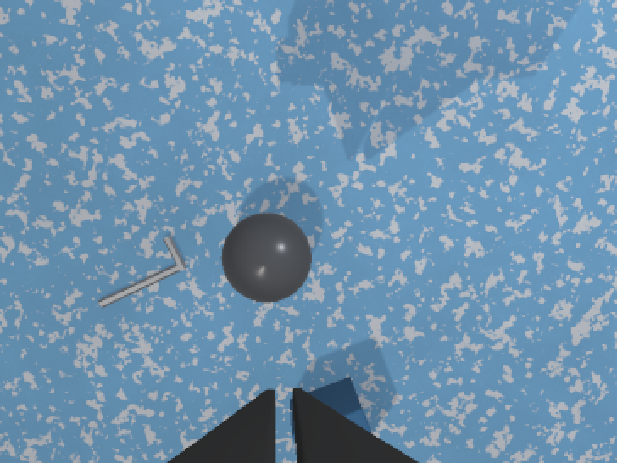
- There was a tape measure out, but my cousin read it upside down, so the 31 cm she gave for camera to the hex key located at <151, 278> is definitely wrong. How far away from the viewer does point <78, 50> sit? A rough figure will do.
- 24 cm
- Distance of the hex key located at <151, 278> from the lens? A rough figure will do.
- 25 cm
